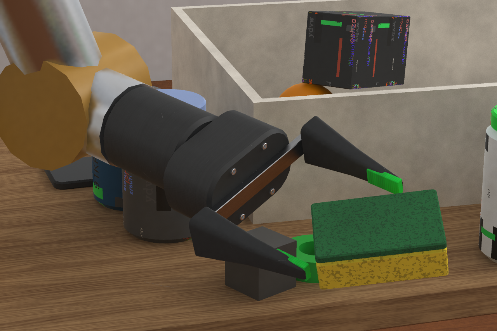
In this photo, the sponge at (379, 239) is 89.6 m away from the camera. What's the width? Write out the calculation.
89.6 m can't be right, so I'll go by the picture.
Depth: about 89.6 cm
Endpoints: (314, 246), (444, 231)
Apparent size = sqrt((444 - 314)^2 + (246 - 231)^2) = 131 px
Focal length: about 1350 px
True size = depth * apparent size / focal length = 89.6 * 131 / 1350 = 8.7 cm
